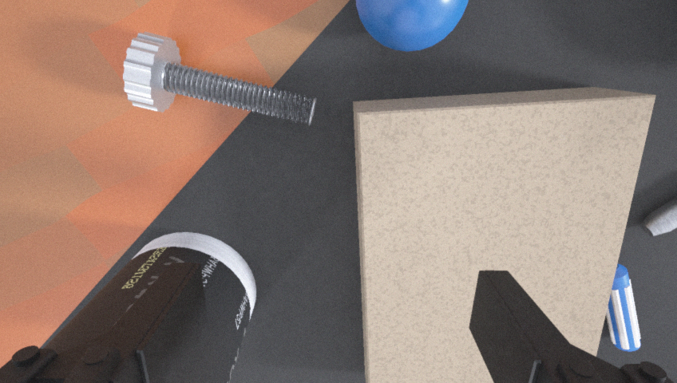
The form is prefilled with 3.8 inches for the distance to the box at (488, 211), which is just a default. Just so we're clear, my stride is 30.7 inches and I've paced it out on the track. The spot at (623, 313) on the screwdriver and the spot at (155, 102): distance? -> roughly 9.5 inches
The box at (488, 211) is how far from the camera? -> roughly 5.8 inches
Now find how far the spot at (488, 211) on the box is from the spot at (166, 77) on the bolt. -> roughly 5.3 inches
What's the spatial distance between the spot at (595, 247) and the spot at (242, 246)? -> roughly 6.2 inches
